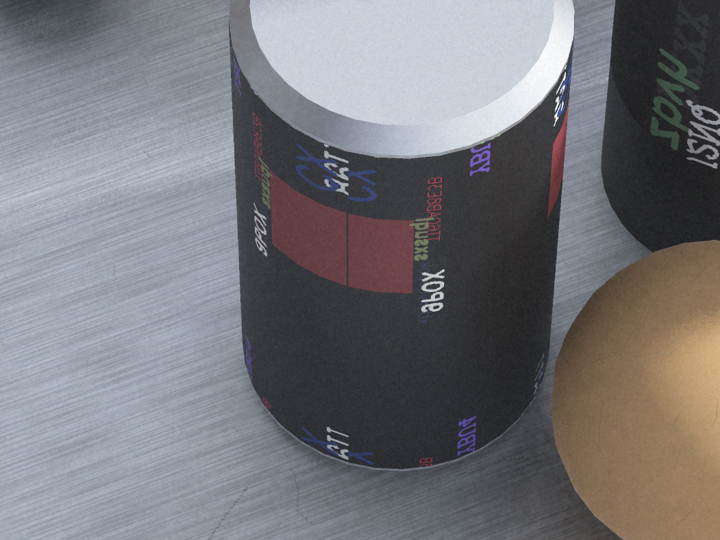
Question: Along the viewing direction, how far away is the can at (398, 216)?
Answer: 0.734 m

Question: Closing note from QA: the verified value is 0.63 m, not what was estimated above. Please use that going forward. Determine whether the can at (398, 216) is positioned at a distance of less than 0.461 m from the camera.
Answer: no

